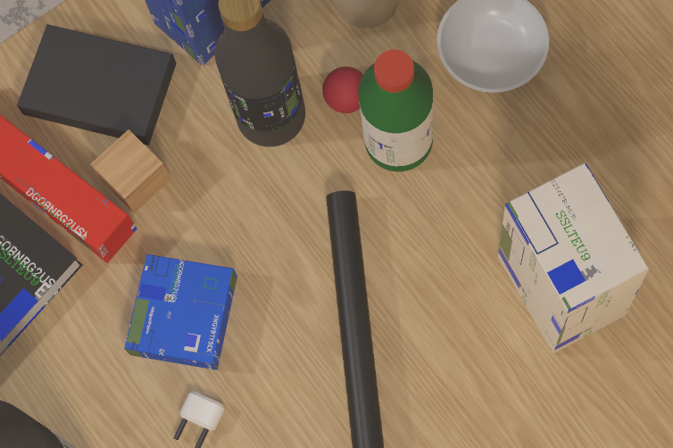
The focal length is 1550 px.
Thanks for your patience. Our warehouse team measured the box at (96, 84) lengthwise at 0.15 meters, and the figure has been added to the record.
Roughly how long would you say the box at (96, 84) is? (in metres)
0.15

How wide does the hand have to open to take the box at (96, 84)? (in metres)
0.1

